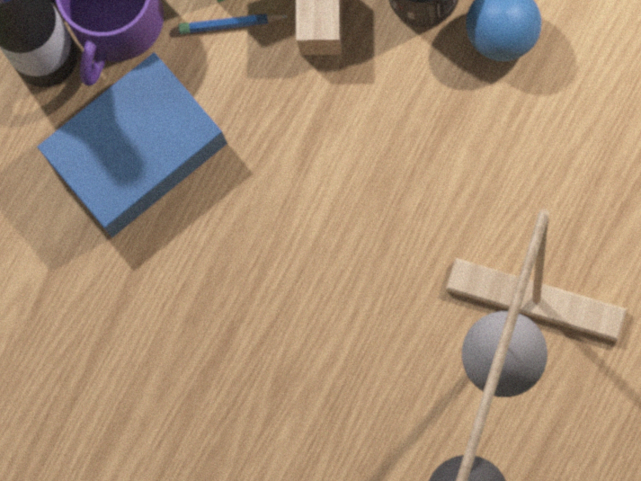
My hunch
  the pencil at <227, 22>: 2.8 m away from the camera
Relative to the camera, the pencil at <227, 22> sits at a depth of 2.3 m.
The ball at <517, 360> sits 1.9 m from the camera.
